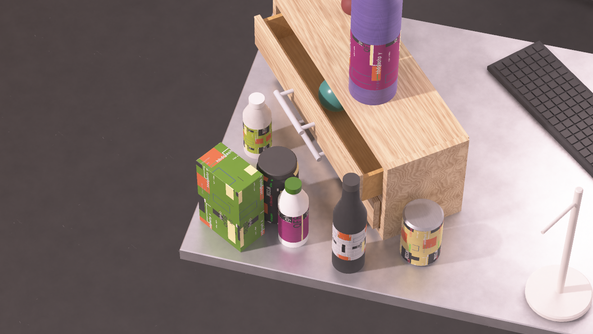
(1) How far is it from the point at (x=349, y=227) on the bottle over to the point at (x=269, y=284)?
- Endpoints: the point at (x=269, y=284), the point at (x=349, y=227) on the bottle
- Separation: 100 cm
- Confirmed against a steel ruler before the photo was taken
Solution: 100 cm
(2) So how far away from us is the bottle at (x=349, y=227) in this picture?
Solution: 239 cm
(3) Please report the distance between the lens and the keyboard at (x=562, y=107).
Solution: 265 cm
